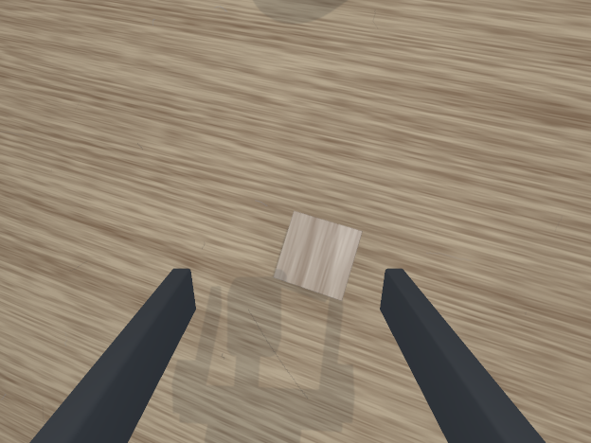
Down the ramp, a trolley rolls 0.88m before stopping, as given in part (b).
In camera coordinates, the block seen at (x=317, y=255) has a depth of 0.14m.
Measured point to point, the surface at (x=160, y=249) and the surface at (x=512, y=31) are 0.28m apart.
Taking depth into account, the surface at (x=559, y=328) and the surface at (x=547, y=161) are 0.1m apart.
